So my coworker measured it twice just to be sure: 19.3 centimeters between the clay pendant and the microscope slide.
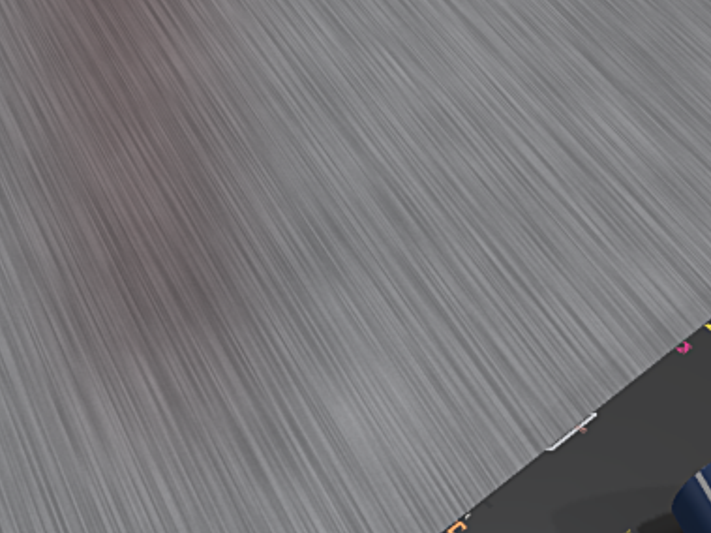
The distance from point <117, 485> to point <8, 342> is 5 centimeters.
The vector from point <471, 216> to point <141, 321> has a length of 9.4 centimeters.
